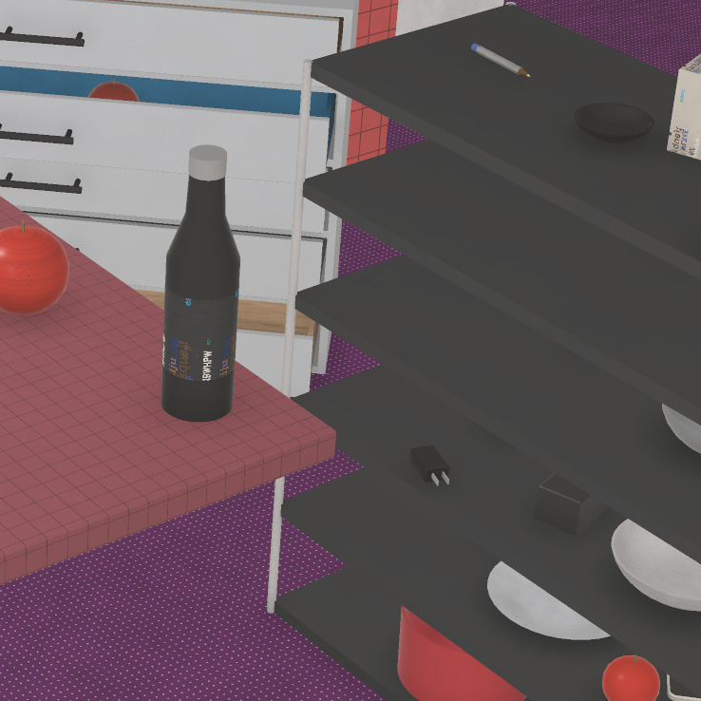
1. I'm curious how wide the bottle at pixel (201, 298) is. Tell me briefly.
The bottle at pixel (201, 298) measures 0.06 meters across.
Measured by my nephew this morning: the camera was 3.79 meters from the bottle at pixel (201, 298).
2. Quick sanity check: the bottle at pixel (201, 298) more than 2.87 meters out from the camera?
yes
